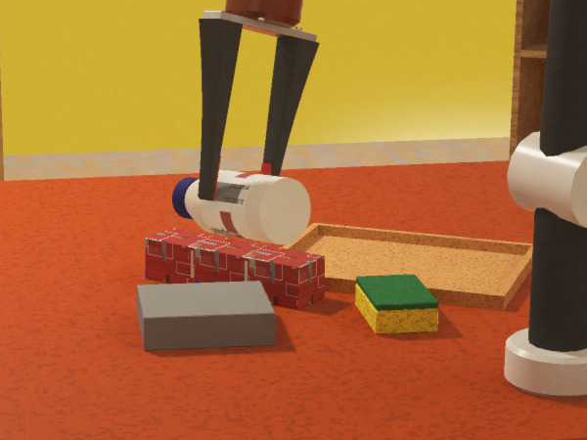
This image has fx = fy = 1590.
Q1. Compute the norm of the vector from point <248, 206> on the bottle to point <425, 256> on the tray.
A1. 64.7 cm

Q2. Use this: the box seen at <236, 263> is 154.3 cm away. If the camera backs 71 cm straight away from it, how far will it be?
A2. 225.3 cm

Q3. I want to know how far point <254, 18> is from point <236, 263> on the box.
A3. 49 cm

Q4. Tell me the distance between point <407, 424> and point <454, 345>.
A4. 19.6 cm

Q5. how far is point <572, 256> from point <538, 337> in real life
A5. 7.7 cm

